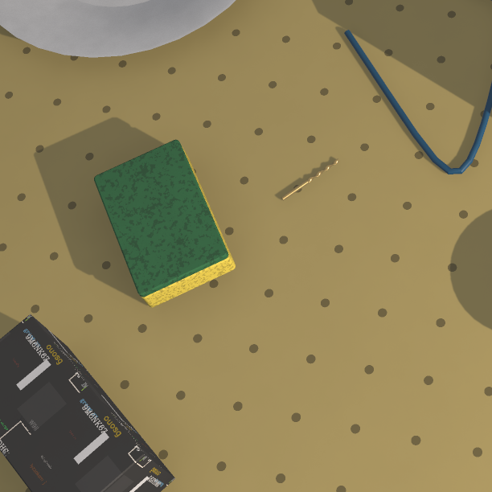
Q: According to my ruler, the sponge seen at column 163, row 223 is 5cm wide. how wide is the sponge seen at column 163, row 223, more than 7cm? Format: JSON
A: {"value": false}
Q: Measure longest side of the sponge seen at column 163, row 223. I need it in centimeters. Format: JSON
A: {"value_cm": 8}
